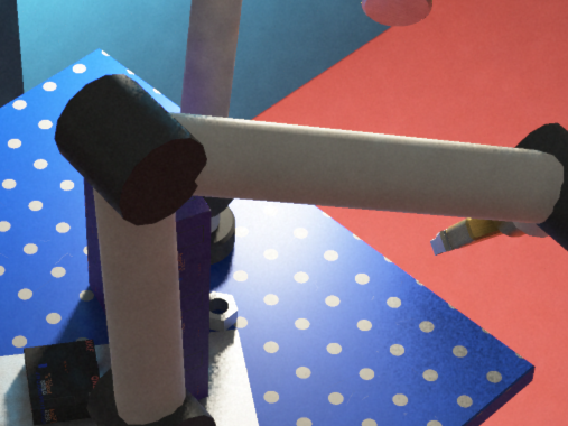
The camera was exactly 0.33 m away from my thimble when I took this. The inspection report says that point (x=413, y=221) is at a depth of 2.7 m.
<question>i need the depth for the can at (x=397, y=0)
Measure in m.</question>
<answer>1.91</answer>
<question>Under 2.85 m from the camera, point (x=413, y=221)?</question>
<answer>Yes</answer>
